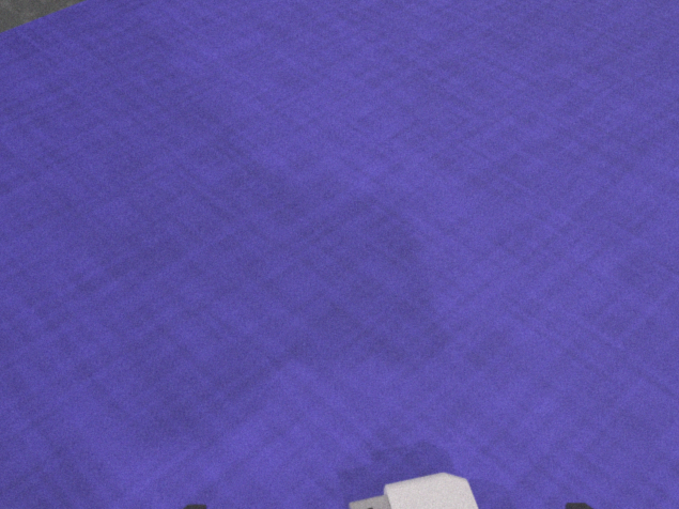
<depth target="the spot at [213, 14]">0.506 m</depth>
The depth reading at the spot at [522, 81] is 0.454 m.
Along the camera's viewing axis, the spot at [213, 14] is 0.506 m out.
